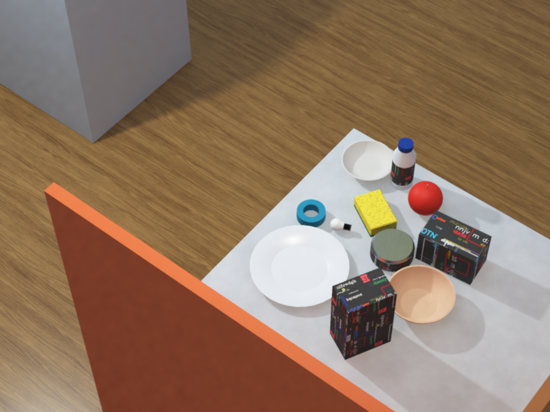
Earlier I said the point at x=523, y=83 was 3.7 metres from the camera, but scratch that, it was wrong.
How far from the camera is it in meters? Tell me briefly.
3.77 metres or so.
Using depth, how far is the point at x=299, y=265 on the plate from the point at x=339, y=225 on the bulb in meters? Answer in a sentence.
I'd say 0.12 metres.
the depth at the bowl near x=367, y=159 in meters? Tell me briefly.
Depth: 2.41 metres.
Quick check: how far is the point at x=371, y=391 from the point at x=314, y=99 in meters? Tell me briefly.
Straight line: 1.78 metres.
